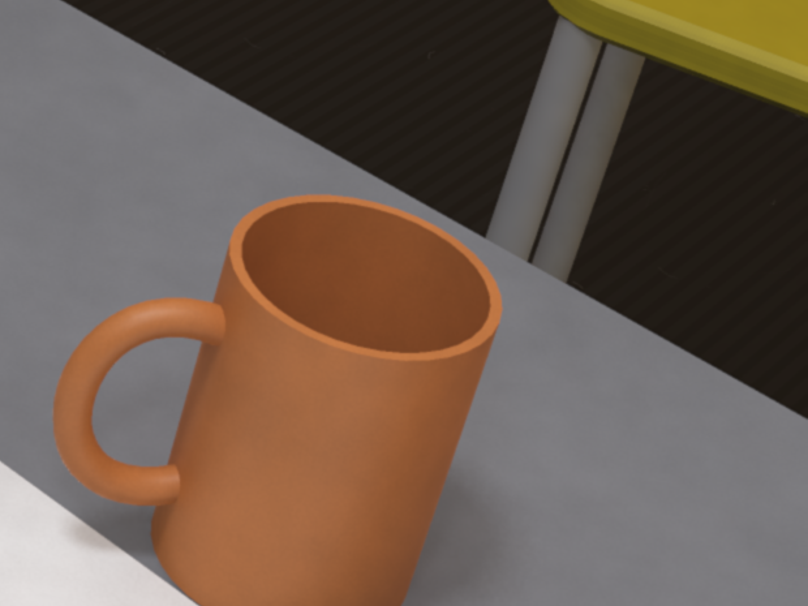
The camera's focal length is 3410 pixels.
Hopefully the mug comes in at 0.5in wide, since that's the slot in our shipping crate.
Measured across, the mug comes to 3.8in.
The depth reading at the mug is 32.6in.
